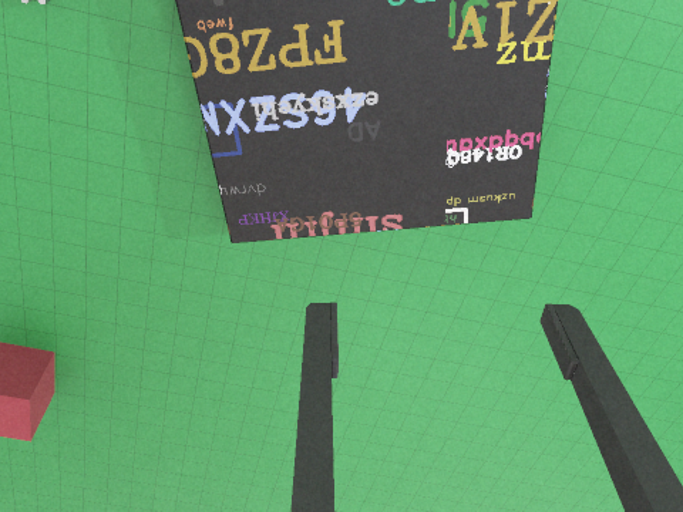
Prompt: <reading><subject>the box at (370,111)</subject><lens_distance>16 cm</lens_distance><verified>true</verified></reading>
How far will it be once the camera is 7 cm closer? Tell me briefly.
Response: It works out to 9 cm.

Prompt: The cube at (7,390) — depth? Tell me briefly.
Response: Seen from the camera, the cube at (7,390) lies at a depth of 21.4 cm.

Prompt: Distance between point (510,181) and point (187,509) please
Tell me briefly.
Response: Point (510,181) and point (187,509) are 23.6 cm apart.

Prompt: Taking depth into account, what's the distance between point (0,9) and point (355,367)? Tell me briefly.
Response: Point (0,9) and point (355,367) are 17.3 cm apart.

